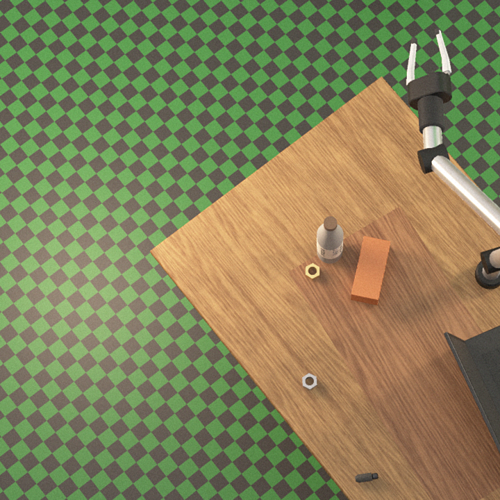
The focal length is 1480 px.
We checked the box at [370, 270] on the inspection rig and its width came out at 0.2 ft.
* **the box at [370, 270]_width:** 0.2 ft
